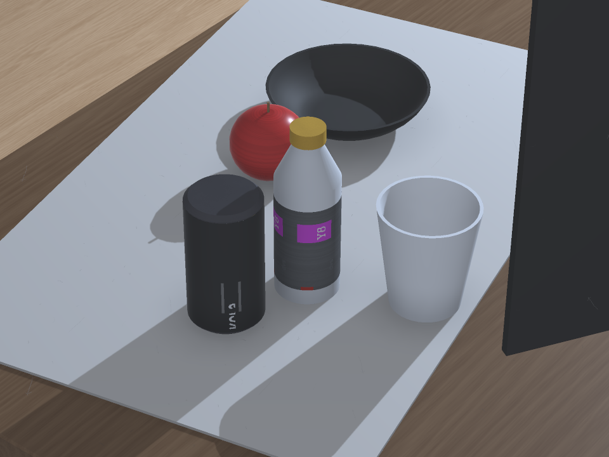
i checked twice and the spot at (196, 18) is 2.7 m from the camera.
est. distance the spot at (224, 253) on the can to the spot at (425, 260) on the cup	0.13 m
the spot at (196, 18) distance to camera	2.7 m
